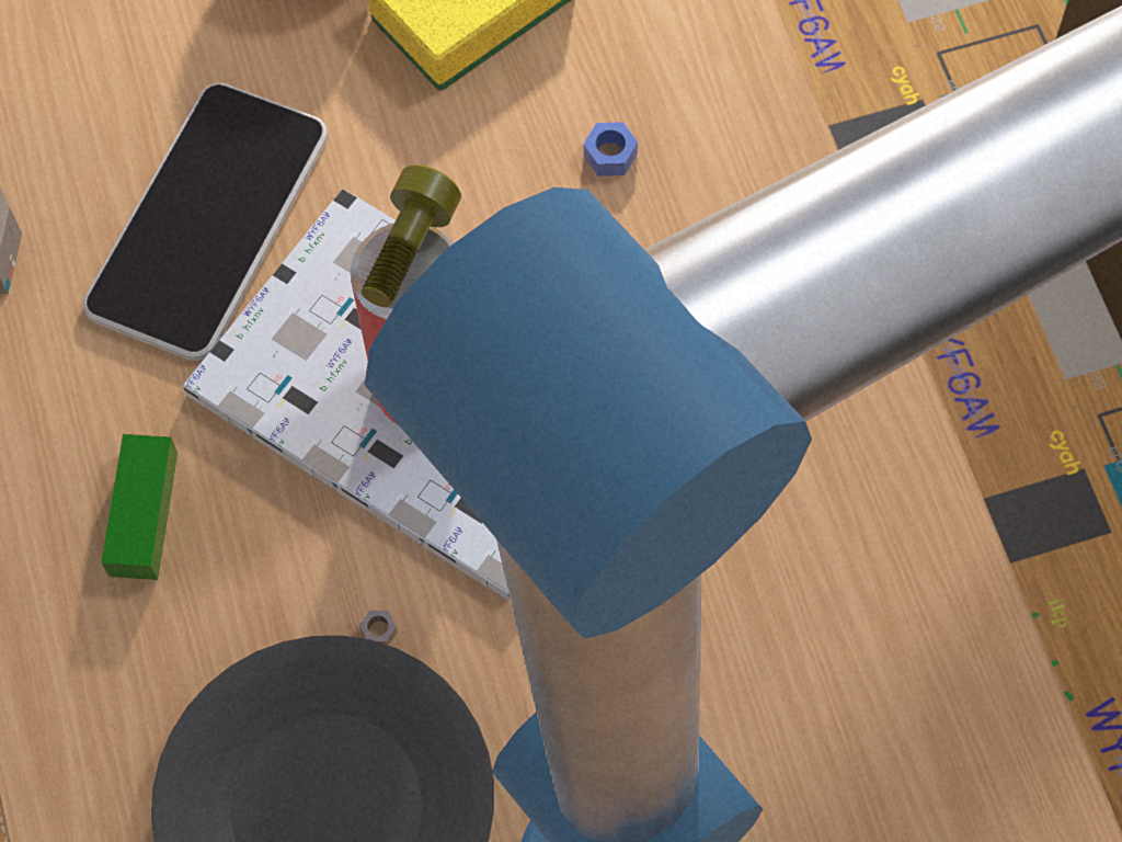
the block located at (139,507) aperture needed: 0.028 m
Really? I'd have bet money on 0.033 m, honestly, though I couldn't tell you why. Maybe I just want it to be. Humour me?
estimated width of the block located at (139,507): 0.028 m
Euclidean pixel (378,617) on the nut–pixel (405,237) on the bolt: 0.208 m
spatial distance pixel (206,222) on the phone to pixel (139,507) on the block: 0.171 m
